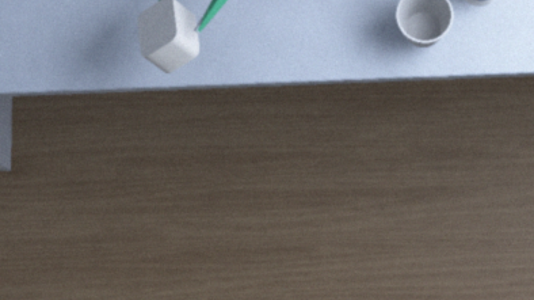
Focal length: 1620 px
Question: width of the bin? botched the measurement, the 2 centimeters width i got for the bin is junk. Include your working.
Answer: Depth ≈ 247.7 cm
Opposite edges: (141, 51), (194, 18)
Size in pixels = sqrt((194 - 141)^2 + (51 - 18)^2) = 62 px
Actual size = depth * size in pixels / focal length = 247.7 * 62 / 1620 = 9.5 cm
